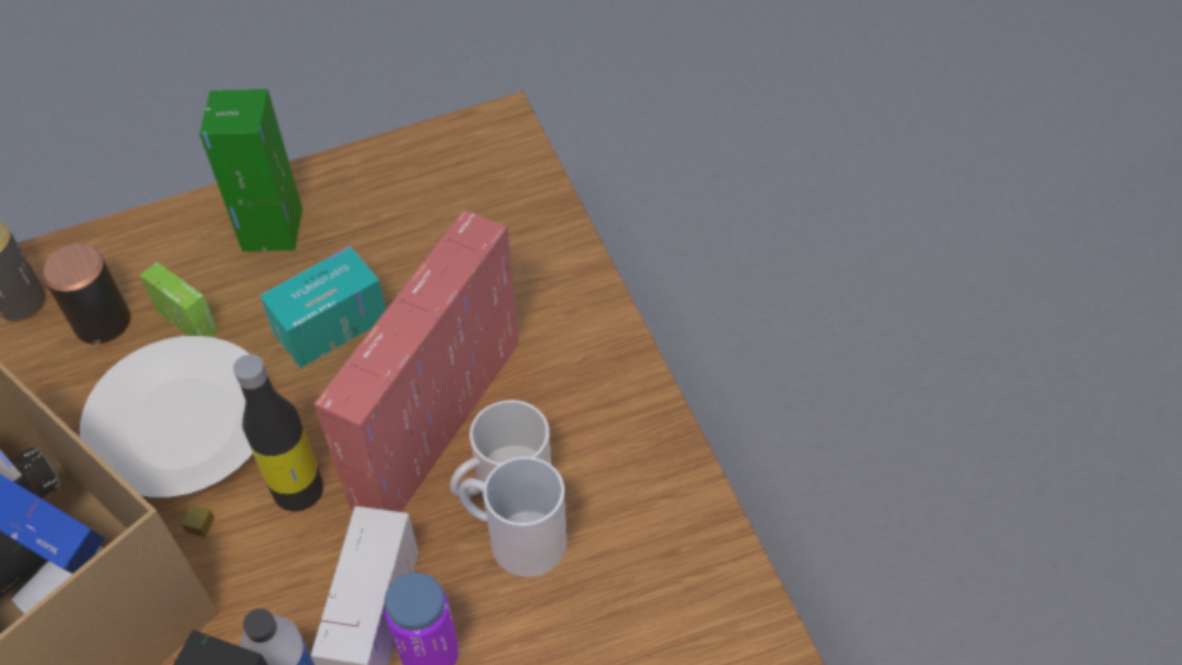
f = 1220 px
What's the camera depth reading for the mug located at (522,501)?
133.3 centimetres.
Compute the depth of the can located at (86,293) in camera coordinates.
145.3 centimetres.
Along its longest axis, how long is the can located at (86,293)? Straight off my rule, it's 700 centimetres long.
700 centimetres can't be right. It looks like about 12.4 centimetres.
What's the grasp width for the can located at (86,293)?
7 centimetres.
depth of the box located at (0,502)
116.6 centimetres.
